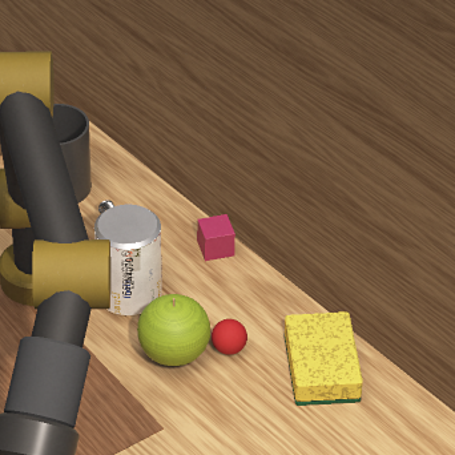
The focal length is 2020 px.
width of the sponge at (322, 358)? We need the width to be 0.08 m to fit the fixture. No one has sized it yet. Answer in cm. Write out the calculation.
Depth ~ 218.5 cm
Opposite edges: (288, 364), (357, 353)
Size in pixels = sqrt((357 - 288)**2 + (364 - 353)**2) = 70 px
Real size = depth * size in pixels / focal length = 218.5 * 70 / 2020 = 7.6 cm
